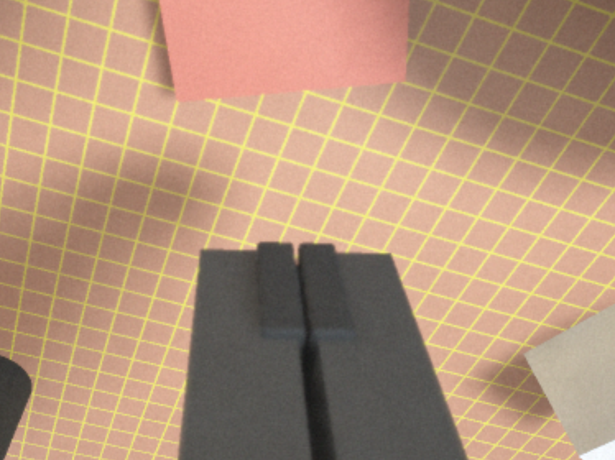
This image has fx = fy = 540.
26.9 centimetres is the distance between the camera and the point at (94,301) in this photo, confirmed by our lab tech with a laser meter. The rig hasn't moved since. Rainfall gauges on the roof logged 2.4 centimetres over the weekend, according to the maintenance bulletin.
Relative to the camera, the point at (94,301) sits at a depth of 26.9 centimetres.
